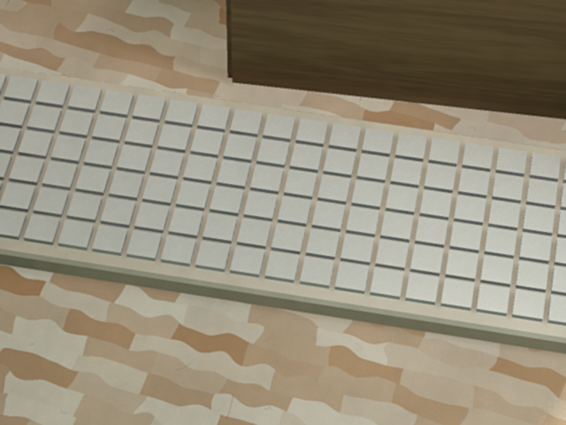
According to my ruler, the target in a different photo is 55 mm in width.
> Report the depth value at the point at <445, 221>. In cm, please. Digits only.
96.3
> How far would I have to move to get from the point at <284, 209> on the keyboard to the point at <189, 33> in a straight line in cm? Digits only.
15.7
